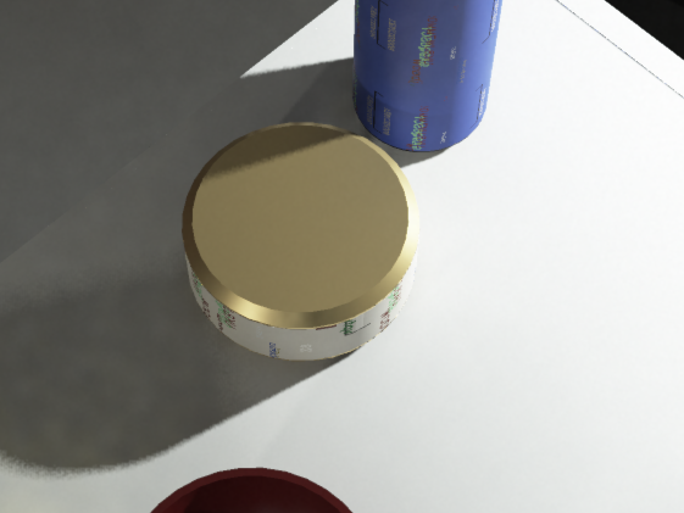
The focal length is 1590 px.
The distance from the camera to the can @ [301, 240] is 56 centimetres.
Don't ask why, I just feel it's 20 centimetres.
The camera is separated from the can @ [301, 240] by 56 centimetres.
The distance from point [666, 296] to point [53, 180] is 176 centimetres.
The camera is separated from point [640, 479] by 55 centimetres.
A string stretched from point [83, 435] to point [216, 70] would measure 183 centimetres.
